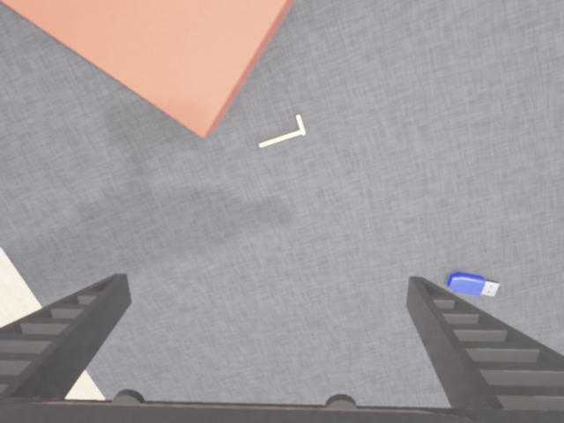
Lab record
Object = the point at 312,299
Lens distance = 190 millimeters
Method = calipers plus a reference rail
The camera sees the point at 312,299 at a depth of 190 millimeters.
